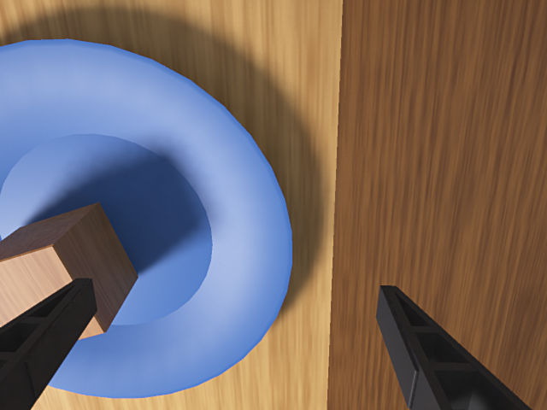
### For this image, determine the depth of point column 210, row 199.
Roughly 22.9 centimetres.

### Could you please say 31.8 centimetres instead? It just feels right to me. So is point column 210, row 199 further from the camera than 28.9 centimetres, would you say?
no

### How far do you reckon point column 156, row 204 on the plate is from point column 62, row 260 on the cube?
Roughly 6 centimetres in a straight line.

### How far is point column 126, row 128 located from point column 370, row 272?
It comes to 16.5 centimetres.

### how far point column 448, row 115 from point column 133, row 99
Looks like 16.3 centimetres.

